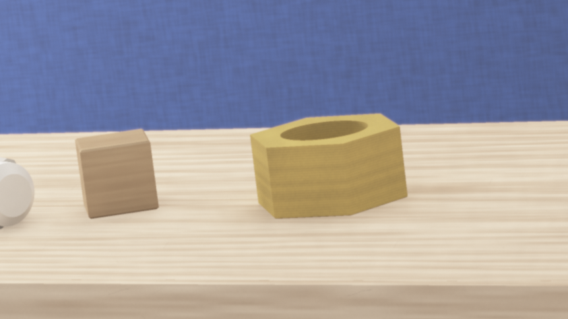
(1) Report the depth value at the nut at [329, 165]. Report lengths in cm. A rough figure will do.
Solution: 75 cm
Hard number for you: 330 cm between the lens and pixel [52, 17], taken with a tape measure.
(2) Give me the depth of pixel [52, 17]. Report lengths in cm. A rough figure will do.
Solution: 330 cm
